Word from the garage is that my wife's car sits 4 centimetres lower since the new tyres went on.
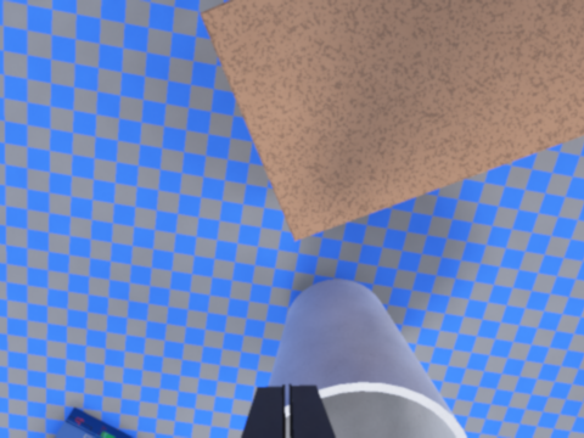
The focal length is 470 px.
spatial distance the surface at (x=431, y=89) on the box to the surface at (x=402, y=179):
3 centimetres
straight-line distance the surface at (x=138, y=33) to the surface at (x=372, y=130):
12 centimetres
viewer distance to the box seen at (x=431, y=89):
16 centimetres
